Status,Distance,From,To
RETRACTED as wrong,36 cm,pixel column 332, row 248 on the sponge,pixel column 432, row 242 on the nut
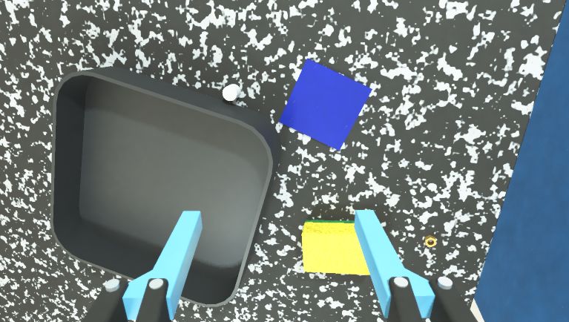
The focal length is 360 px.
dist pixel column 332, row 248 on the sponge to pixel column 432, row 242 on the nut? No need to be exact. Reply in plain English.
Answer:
The vector from pixel column 332, row 248 on the sponge to pixel column 432, row 242 on the nut has a length of 13 cm.
